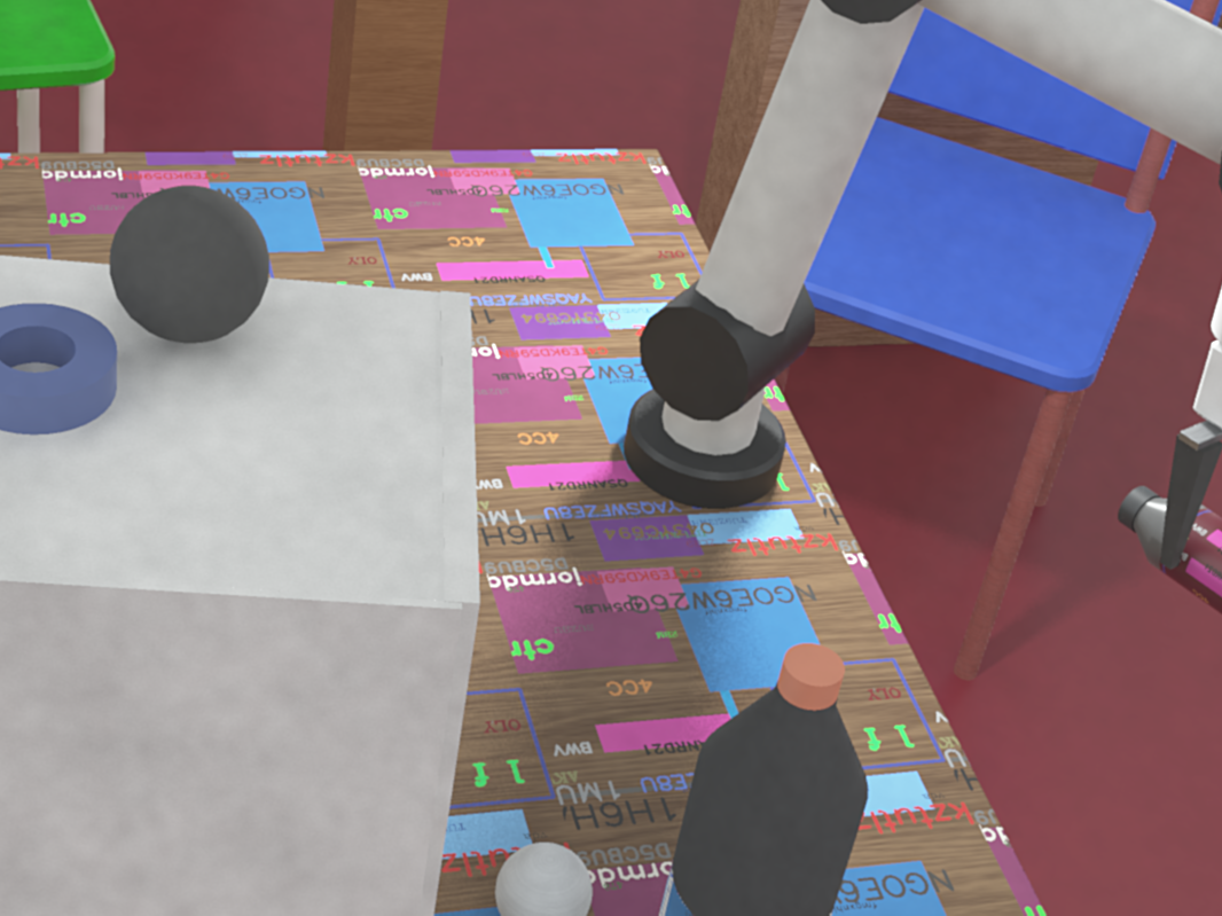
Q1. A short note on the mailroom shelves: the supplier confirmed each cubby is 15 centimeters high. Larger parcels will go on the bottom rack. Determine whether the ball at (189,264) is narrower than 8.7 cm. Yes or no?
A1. Yes

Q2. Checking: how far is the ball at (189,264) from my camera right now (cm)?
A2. 90.6

